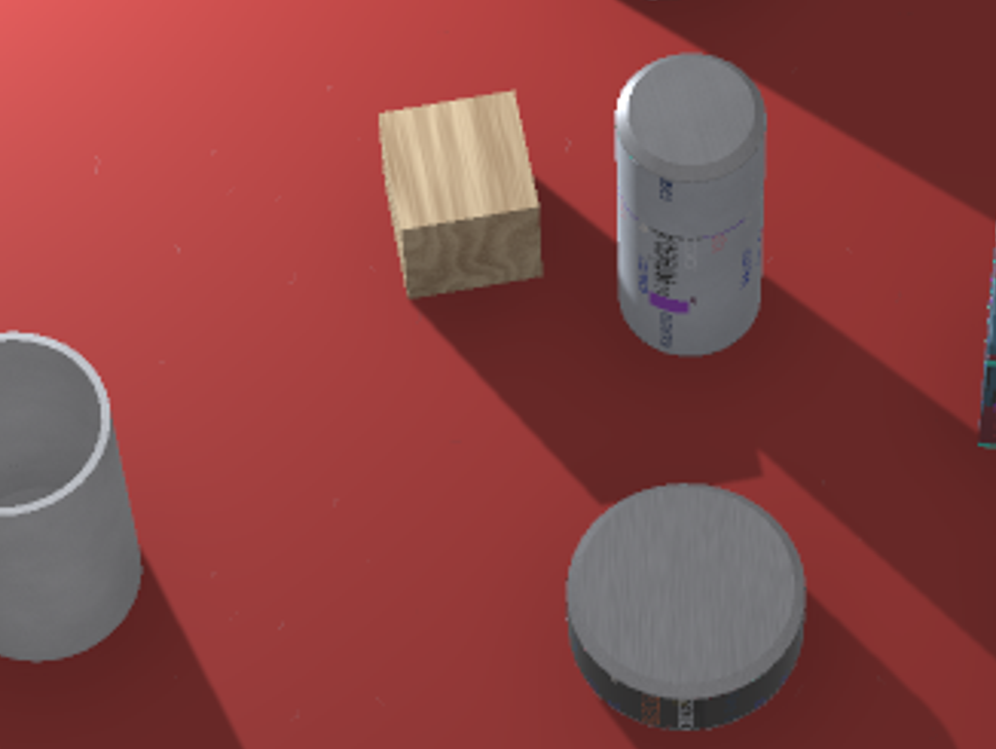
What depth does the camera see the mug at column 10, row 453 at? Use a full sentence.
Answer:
In camera coordinates, the mug at column 10, row 453 has a depth of 1.77 m.
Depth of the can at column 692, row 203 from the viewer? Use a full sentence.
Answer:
Seen from the camera, the can at column 692, row 203 lies at a depth of 1.73 m.
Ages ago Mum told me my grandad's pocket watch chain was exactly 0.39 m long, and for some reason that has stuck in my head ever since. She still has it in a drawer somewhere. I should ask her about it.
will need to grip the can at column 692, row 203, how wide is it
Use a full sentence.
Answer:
The can at column 692, row 203 has a width of 0.05 m.
